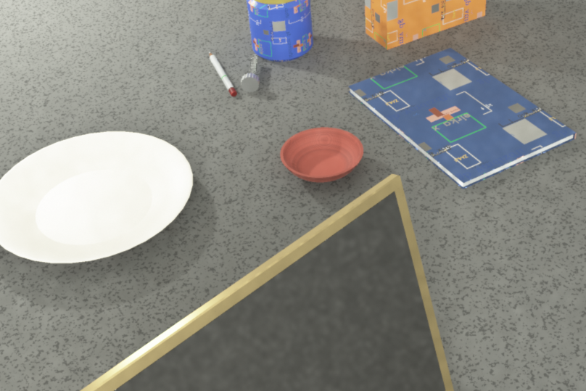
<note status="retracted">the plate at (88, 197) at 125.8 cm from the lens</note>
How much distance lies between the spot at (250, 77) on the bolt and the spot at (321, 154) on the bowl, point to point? About 17.1 cm, straight-line.
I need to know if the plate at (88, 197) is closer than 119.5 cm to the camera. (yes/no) Yes.
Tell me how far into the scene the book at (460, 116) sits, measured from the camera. The book at (460, 116) sits about 105 cm away.
